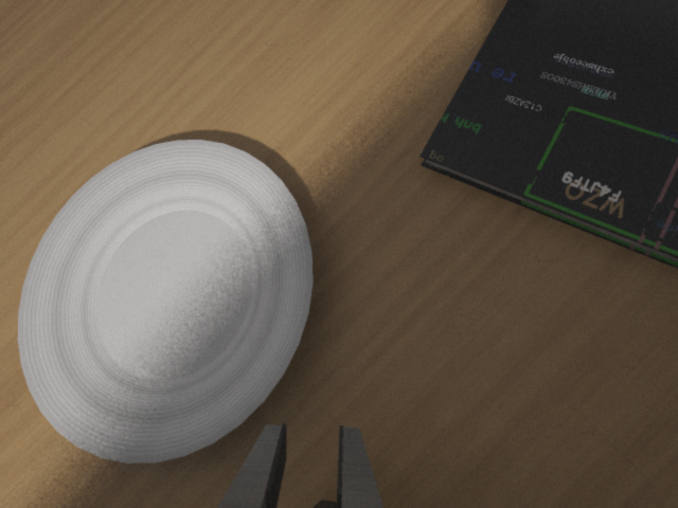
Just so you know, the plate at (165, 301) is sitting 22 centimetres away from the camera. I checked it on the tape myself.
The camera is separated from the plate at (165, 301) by 22 centimetres.
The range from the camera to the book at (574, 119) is 19 centimetres.
